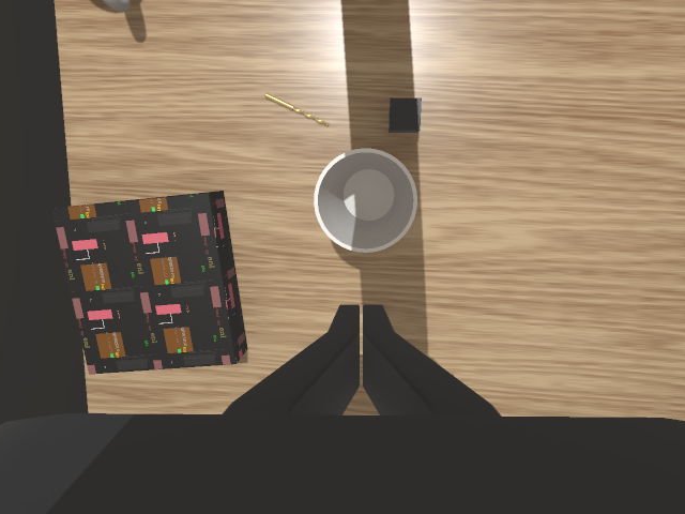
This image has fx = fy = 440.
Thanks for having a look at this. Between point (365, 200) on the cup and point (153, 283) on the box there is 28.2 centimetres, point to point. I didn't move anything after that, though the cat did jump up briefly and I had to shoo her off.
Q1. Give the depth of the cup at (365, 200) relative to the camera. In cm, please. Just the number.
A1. 55.3

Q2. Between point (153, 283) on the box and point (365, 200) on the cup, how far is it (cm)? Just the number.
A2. 28.2

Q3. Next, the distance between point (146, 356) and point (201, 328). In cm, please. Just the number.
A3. 8.5

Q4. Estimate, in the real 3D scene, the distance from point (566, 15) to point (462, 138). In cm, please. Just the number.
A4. 17.6

